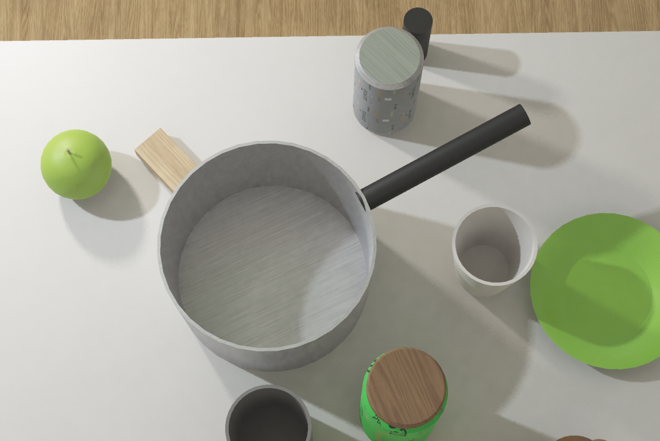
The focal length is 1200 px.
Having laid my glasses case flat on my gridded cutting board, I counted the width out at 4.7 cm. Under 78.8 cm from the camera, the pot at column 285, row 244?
No.
